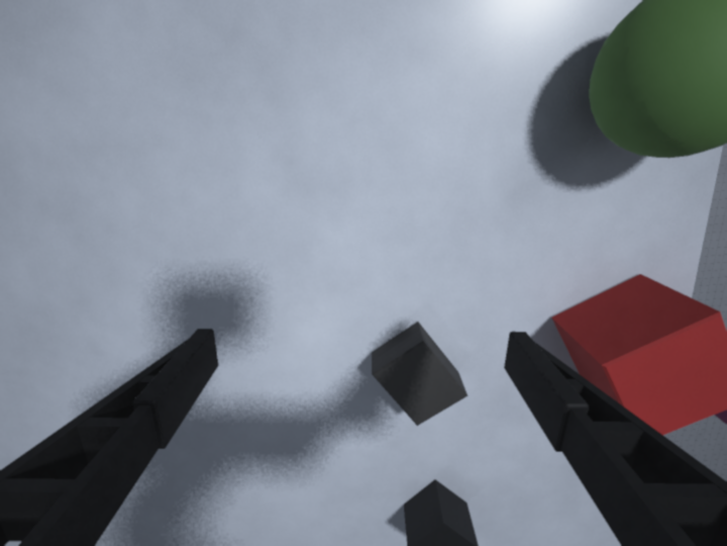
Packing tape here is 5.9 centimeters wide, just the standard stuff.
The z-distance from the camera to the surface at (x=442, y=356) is 22.4 centimeters.
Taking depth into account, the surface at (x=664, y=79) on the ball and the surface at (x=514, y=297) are 12.3 centimeters apart.
